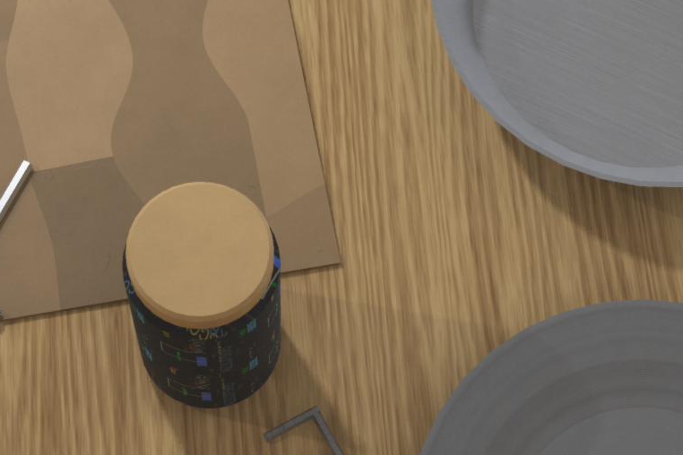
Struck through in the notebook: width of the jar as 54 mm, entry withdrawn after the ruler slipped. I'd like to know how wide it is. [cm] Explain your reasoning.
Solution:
Depth ~ 95.1 cm
Opposite edges: (128, 296), (280, 294)
Span in the image = sqrt((280 - 128)**2 + (296 - 294)**2) = 152 px
Focal length ~ 2040 px
Physical span = depth * span in the image / focal length = 95.1 * 152 / 2040 = 7.1 cm
